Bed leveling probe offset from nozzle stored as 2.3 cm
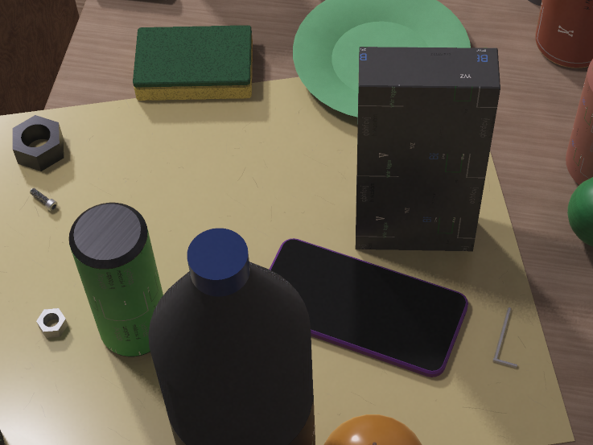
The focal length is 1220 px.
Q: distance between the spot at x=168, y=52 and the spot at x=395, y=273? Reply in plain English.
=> Going straight from the spot at x=168, y=52 to the spot at x=395, y=273 covers 28.5 cm.
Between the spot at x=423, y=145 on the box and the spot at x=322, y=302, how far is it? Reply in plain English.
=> A string stretched from the spot at x=423, y=145 on the box to the spot at x=322, y=302 would measure 15.6 cm.
